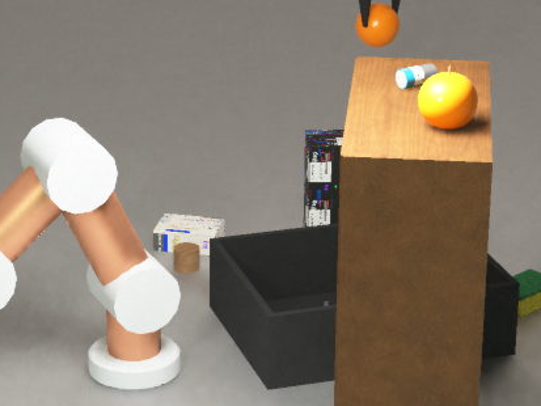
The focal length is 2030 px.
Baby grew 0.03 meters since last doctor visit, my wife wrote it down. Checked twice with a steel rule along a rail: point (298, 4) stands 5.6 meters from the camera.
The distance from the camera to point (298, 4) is 5.6 meters.
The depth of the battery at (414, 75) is 3.09 meters.
